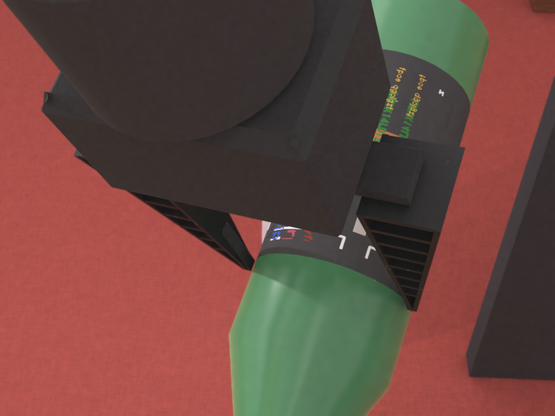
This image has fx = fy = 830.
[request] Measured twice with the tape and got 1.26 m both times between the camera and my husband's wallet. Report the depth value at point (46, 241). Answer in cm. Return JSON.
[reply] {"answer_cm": 159.4}
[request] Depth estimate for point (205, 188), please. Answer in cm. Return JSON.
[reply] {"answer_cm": 24}
